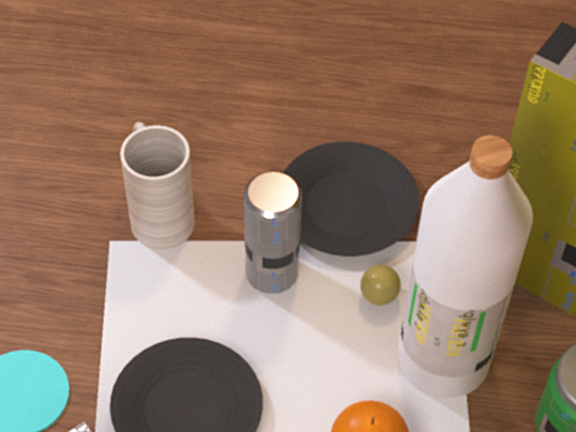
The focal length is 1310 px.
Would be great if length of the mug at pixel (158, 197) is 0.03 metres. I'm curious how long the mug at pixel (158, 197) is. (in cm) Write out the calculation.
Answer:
Depth ≈ 128.5 cm
Endpoints: (153, 126), (162, 248)
Apparent size = √((162 - 153)² + (248 - 126)²) = 122 px
Real size = depth · apparent size / focal length = 128.5 · 122 / 1310 = 12.0 cm
